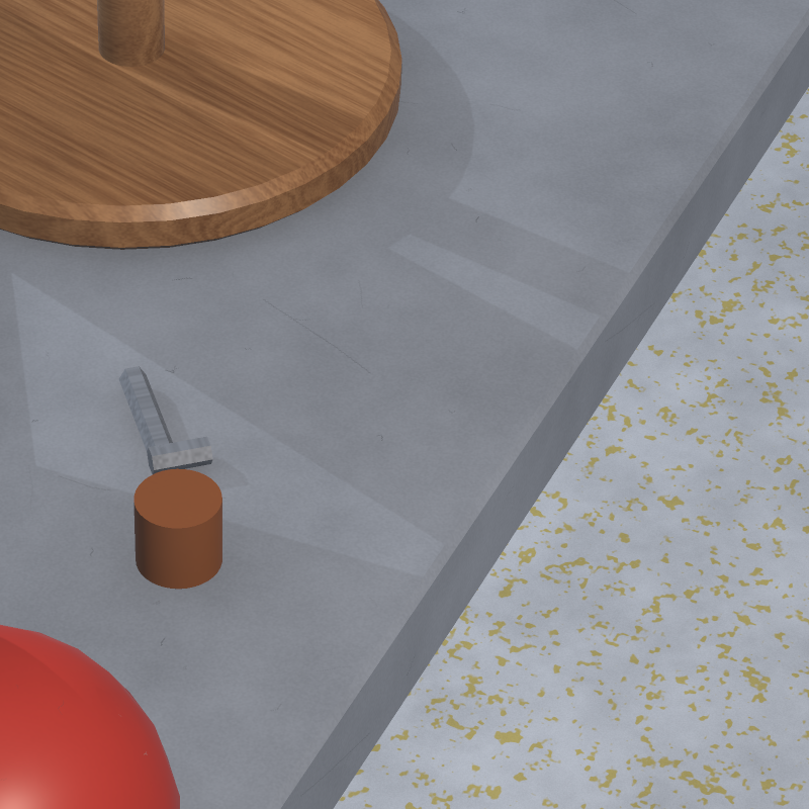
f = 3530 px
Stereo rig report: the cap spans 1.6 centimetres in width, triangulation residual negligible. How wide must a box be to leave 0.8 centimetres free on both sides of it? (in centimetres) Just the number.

3.2

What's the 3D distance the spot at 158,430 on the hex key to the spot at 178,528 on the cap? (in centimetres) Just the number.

4.1

